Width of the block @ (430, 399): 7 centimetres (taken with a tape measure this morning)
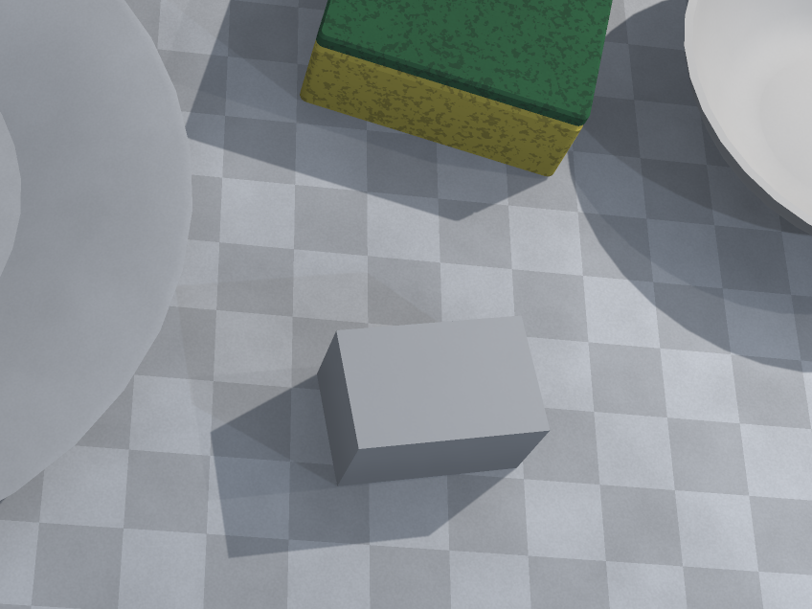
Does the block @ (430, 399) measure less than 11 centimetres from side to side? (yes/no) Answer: Yes
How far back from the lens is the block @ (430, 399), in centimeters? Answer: 46 centimetres
